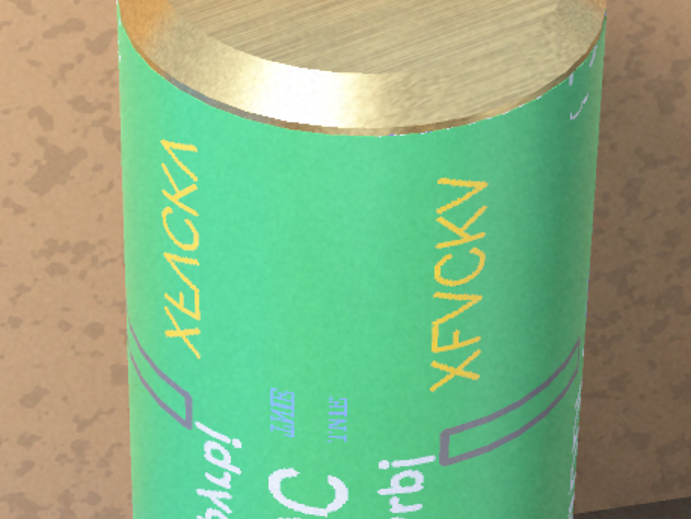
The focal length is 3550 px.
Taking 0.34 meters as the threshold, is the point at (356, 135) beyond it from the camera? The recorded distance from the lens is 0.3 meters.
No.
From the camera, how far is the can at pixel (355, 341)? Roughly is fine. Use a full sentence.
Measured from the camera, the can at pixel (355, 341) is 0.31 meters away.
